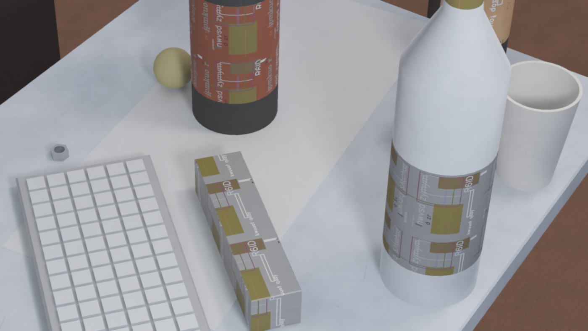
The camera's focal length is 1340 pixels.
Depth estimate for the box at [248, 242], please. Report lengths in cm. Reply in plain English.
It's 117.4 cm away.
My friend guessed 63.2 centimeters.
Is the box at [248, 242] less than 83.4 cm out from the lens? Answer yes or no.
no
